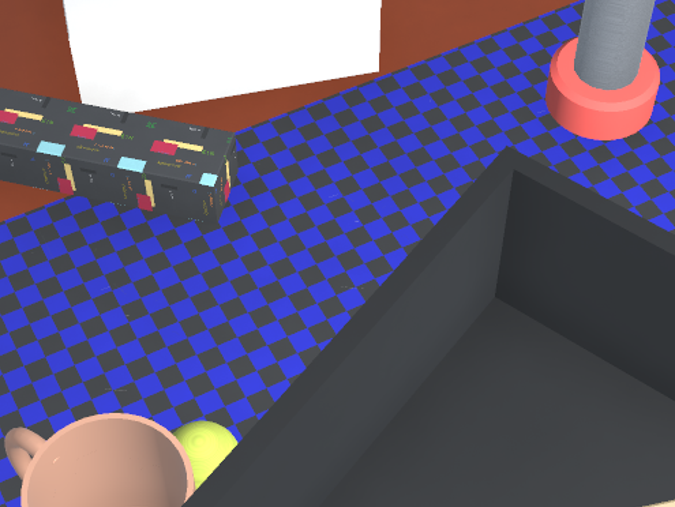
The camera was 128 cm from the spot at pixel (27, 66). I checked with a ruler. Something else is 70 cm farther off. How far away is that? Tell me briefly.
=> It works out to 198 cm.
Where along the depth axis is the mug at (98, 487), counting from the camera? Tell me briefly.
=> The distance between the lens and the mug at (98, 487) is 98 cm.
